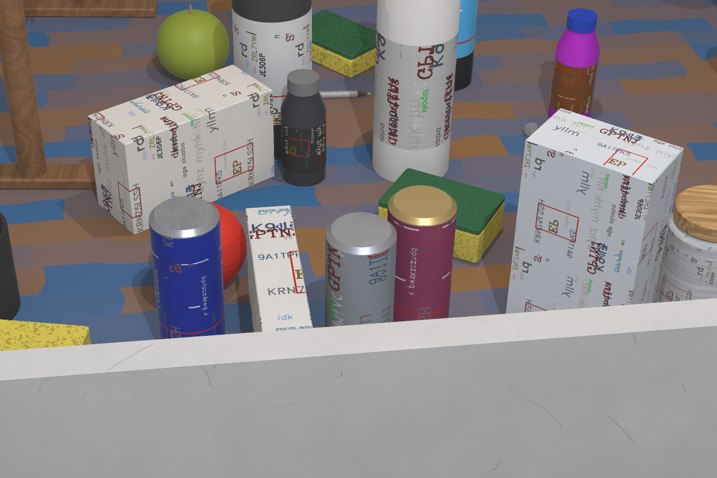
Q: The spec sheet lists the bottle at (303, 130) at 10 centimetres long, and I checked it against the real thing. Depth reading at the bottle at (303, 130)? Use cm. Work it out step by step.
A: True size ~ 10.0 cm (your figure)
Opposite edges: (303, 69), (303, 186)
Size in the image = 186 - 69 = 117 px
Focal length ~ 1270 px
Distance from the camera = focal length * true size / size in the image = 1270 * 10.0 / 117 = 108.5 cm
